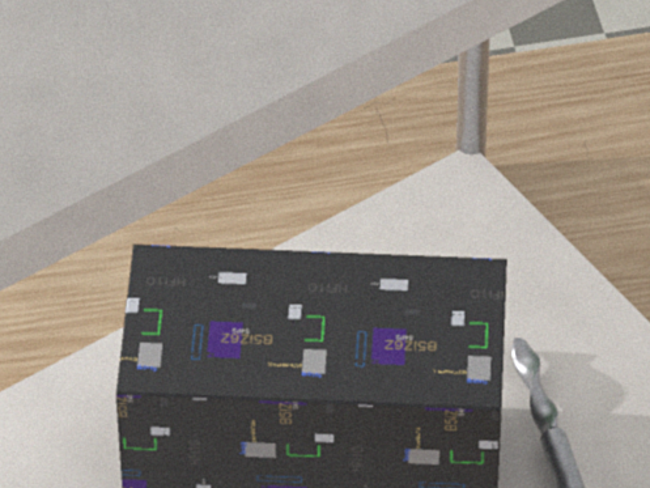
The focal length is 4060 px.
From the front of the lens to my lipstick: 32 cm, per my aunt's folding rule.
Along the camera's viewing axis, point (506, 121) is 147 cm out.
